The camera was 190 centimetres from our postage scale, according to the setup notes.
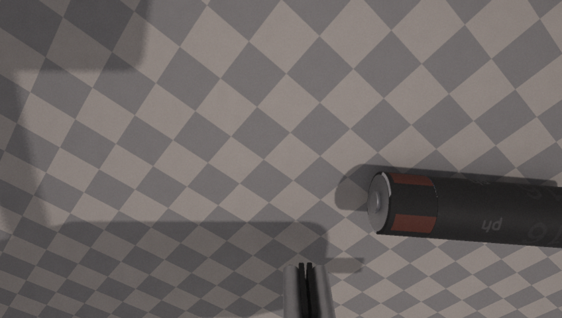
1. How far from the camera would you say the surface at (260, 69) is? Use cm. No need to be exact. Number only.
9
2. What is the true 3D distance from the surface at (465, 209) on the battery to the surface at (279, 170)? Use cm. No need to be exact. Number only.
6
